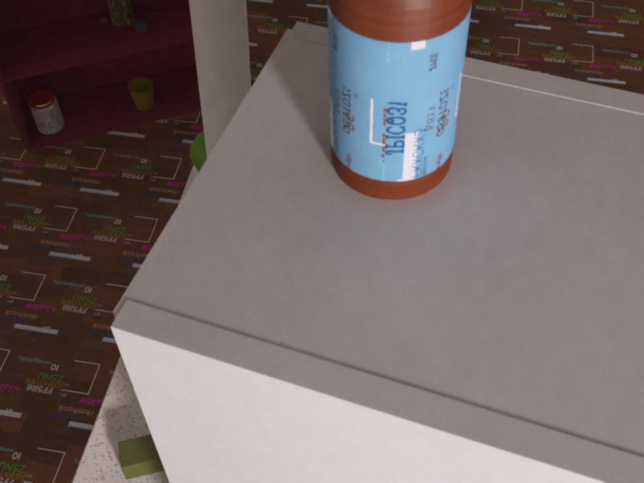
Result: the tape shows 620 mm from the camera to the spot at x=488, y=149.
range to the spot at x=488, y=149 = 620 mm
